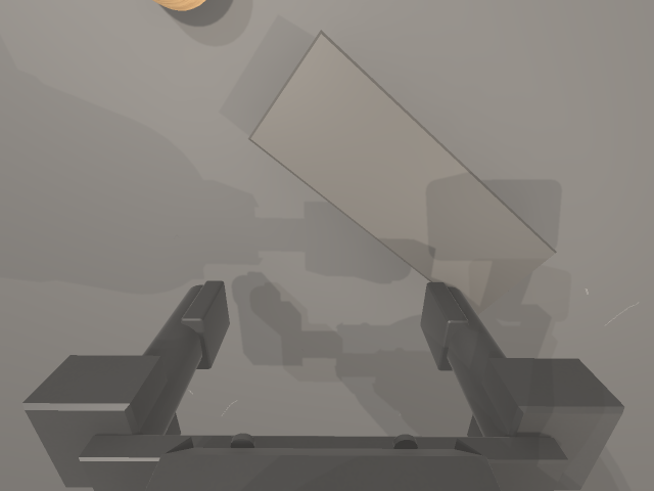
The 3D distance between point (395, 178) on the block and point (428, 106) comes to 1.5 in.
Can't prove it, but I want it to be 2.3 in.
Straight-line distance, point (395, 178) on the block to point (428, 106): 1.5 in.
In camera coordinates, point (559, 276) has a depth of 6.2 in.
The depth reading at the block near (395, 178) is 4.5 in.
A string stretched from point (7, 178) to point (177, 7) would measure 4.3 in.
